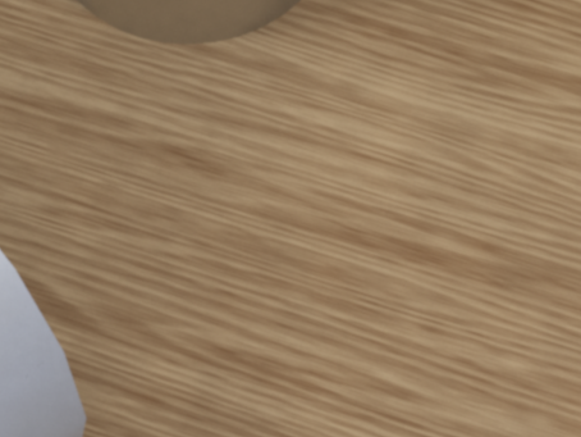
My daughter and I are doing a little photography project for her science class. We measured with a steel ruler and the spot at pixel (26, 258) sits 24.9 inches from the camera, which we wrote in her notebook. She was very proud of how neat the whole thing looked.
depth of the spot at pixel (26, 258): 24.9 inches.
